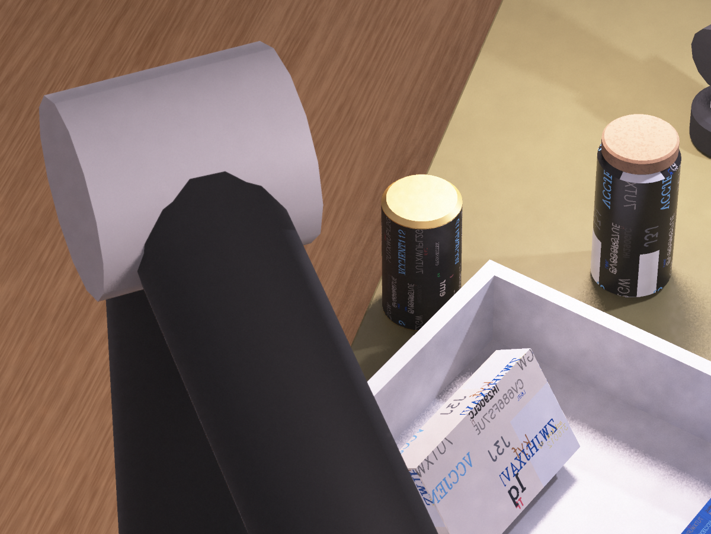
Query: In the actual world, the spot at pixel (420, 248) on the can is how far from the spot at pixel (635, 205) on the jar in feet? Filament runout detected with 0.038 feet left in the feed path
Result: 0.6
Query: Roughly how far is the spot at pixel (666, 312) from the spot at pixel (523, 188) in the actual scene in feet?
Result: 0.6
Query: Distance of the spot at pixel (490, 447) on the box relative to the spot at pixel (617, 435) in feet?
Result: 0.5
